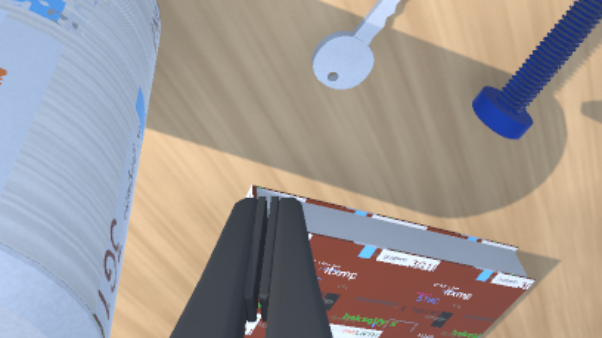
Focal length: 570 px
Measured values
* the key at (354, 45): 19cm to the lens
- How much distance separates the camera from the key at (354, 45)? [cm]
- 19cm
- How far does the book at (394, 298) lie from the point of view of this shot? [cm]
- 26cm
